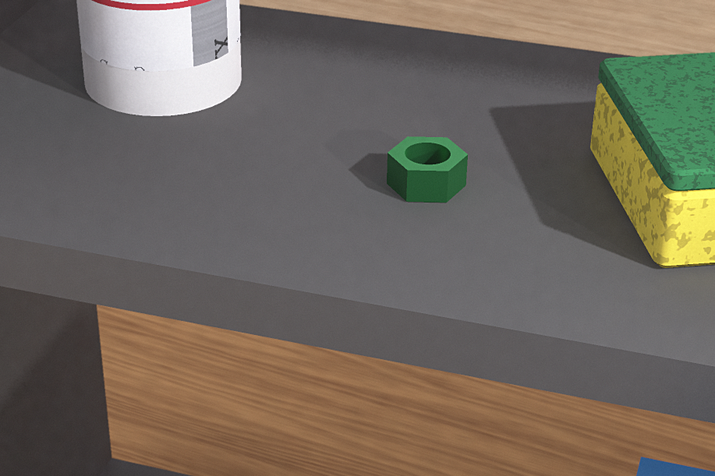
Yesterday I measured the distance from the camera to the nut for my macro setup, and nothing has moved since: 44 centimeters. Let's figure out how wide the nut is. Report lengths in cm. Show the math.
Depth = 44.0 cm (from the question)
Opposite edges: (387, 168), (466, 170)
Size in pixels = sqrt((466 - 387)^2 + (170 - 168)^2) = 79 px
Focal length ≈ 1540 px
Actual size = depth * size in pixels / focal length = 44.0 * 79 / 1540 = 2.3 cm
